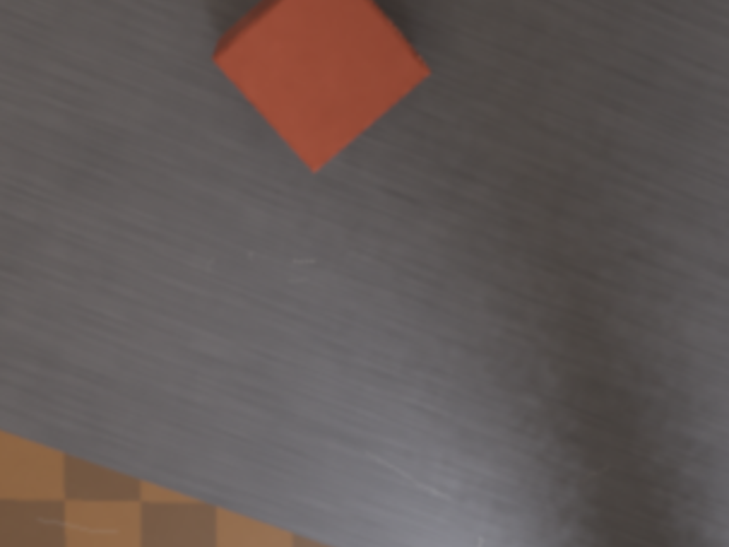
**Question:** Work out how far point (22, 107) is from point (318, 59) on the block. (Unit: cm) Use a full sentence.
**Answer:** A straight line from point (318, 59) on the block to point (22, 107) would be 12.4 cm long.

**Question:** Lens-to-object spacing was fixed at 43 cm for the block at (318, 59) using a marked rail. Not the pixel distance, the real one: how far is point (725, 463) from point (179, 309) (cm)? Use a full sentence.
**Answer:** In the real scene, point (725, 463) and point (179, 309) are separated by 23.1 cm, point to point.

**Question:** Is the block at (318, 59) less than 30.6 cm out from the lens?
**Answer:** no

